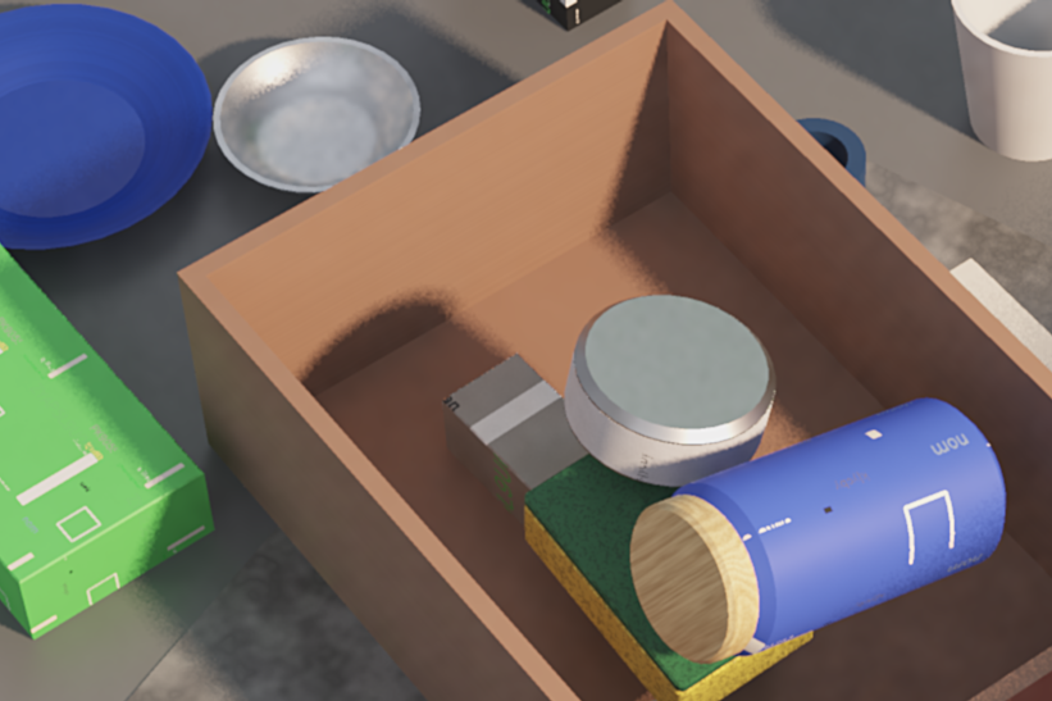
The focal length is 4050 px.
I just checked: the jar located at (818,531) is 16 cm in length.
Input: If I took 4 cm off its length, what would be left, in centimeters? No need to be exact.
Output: 12 cm
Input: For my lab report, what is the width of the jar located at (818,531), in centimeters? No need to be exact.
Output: Approx. 7 cm
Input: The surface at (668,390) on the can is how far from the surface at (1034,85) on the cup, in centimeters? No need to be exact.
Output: Approx. 29 cm
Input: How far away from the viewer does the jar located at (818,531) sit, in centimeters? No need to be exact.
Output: Approx. 163 cm
